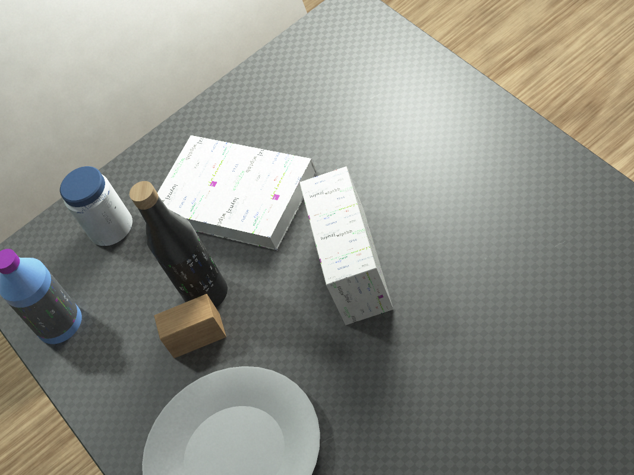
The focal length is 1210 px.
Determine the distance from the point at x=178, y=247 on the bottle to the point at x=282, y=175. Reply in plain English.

It comes to 0.8 feet.

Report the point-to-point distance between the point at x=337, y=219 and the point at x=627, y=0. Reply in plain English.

I'd say 4.5 feet.

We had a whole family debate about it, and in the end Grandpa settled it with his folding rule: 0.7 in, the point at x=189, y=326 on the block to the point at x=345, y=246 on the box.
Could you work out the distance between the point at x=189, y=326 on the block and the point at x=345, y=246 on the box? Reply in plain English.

Roughly 0.7 feet. The 0.7 in figure must have the wrong number or unit.

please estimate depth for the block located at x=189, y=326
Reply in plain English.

Around 5 feet.

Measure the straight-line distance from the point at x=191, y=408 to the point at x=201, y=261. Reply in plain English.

~0.6 feet

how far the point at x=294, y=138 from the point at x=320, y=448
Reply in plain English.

Looks like 1.6 feet.

